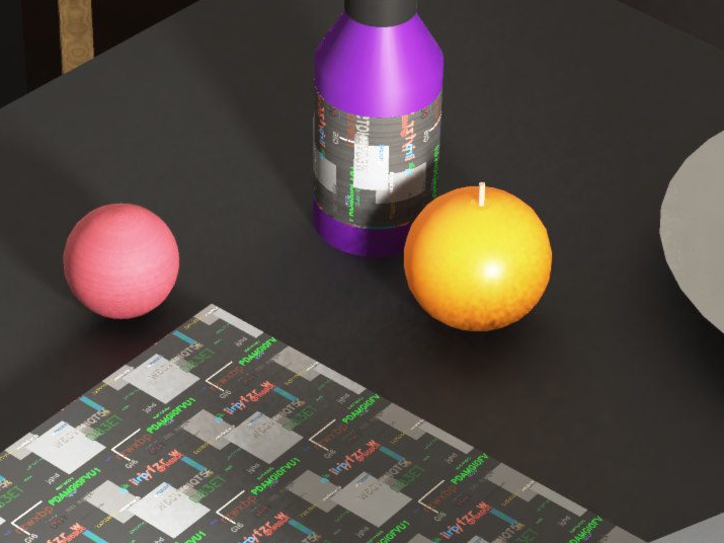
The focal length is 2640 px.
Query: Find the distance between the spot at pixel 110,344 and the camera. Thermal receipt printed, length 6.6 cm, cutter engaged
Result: ~108.5 cm
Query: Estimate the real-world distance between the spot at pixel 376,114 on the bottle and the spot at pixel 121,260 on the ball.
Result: ~12.2 cm
